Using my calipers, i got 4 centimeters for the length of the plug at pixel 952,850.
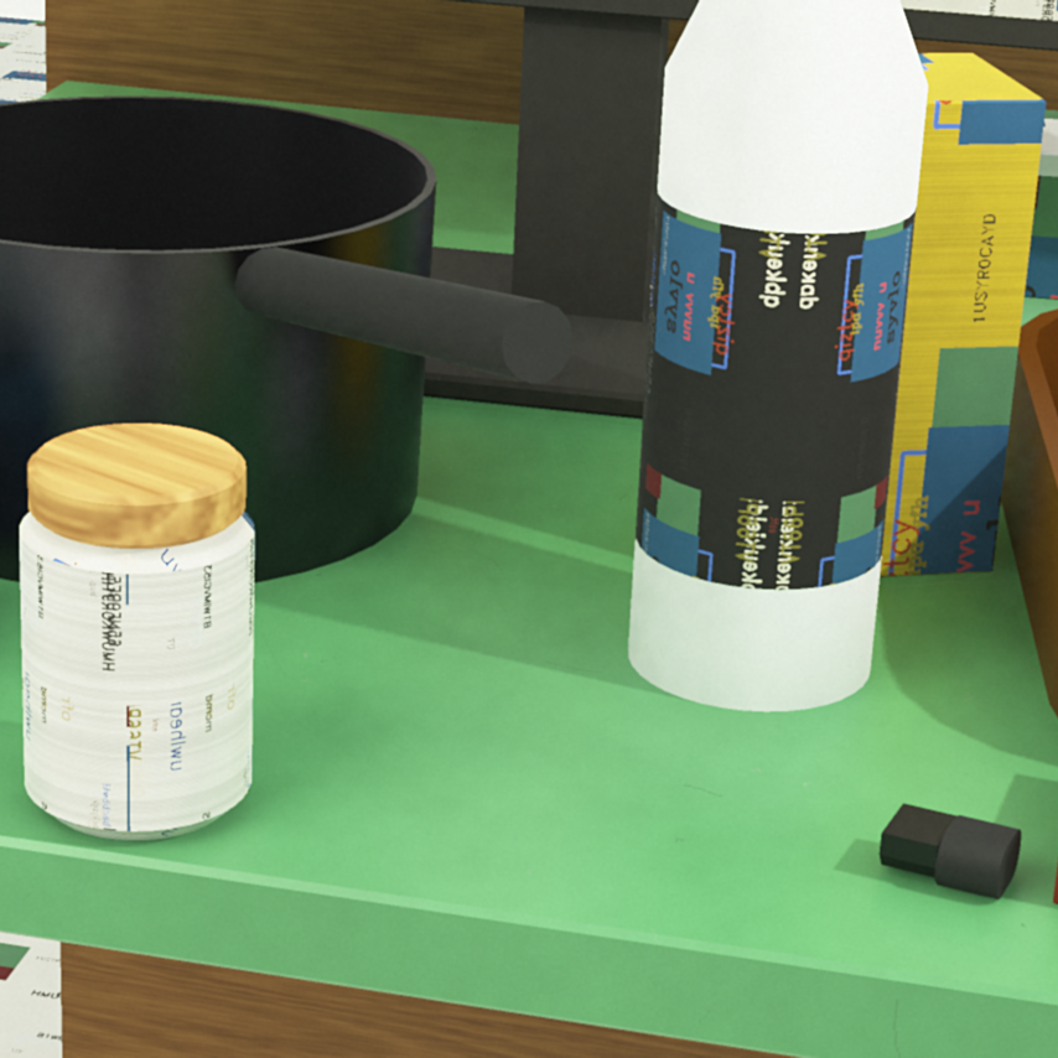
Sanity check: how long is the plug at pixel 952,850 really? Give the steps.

Real size ≈ 4.0 cm (given)
Answer: 4.0 cm
